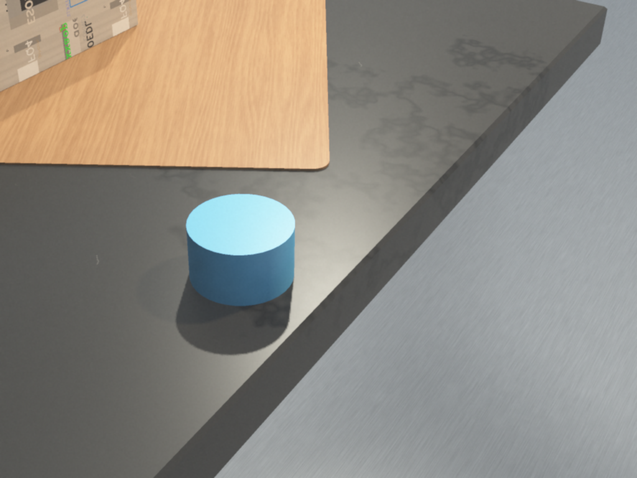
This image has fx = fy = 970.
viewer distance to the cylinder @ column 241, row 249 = 37.1 cm
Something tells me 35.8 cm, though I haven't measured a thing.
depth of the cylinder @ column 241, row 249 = 37.1 cm
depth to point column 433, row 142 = 49.2 cm
